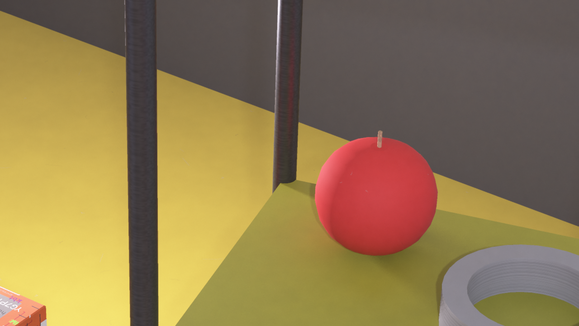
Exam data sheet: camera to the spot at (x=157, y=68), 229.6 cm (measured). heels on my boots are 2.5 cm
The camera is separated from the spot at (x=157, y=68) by 229.6 cm.
